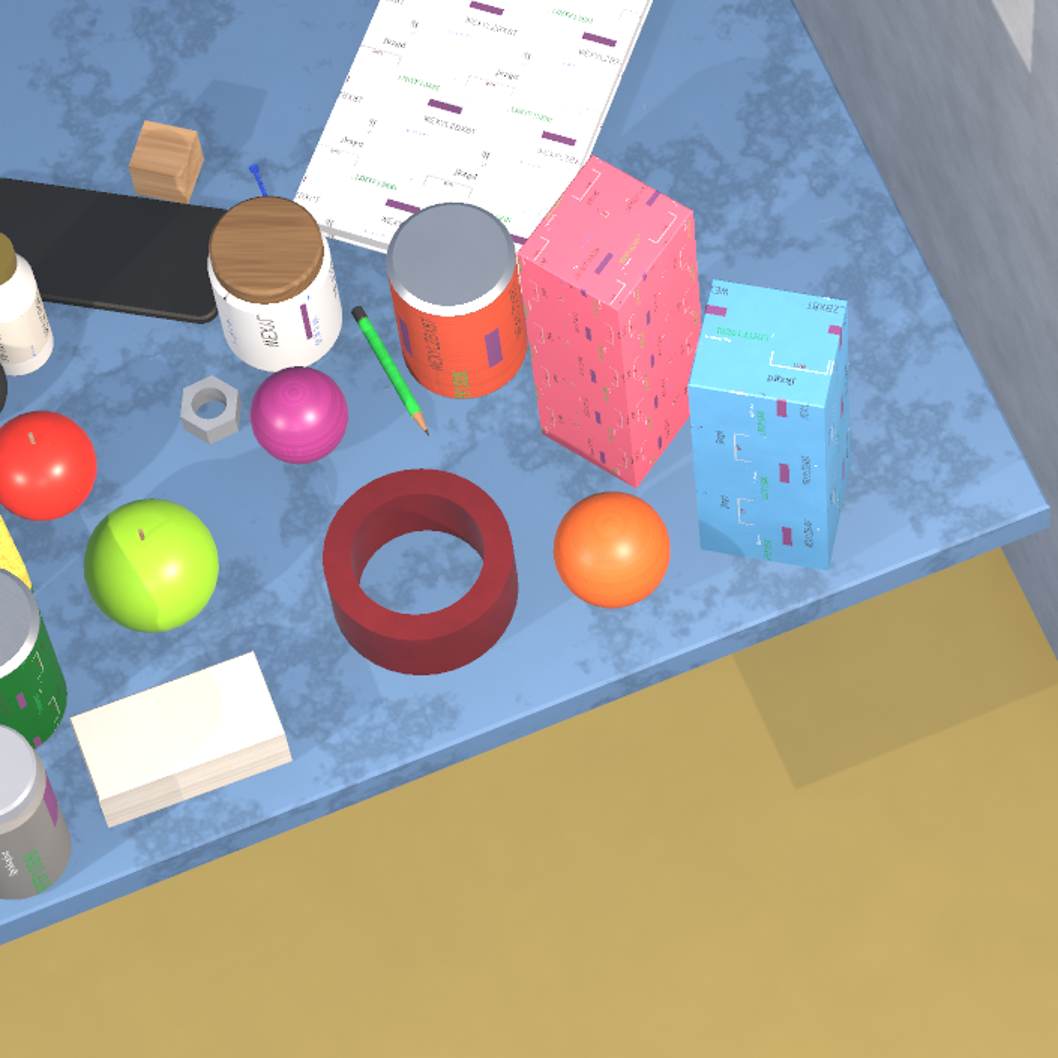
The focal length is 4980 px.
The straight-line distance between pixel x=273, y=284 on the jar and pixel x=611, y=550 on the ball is 0.25 meters.
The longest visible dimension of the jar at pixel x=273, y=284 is 0.1 meters.
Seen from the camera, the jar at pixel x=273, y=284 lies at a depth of 2.84 meters.
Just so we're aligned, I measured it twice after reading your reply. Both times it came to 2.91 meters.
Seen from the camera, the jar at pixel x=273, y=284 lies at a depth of 2.91 meters.
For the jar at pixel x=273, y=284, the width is 0.07 meters.
